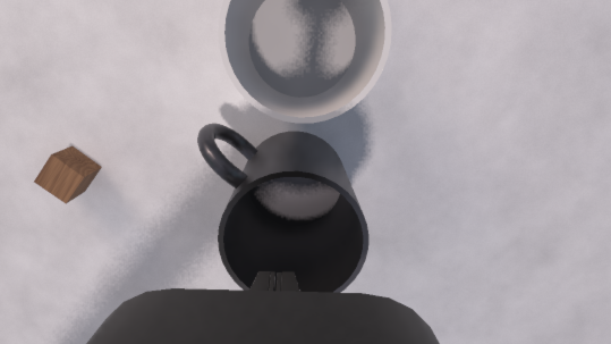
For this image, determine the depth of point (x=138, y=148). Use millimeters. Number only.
287

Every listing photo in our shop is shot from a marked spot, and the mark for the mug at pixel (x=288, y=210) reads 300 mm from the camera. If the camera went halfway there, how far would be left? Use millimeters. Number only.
150

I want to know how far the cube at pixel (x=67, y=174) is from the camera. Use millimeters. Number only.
264

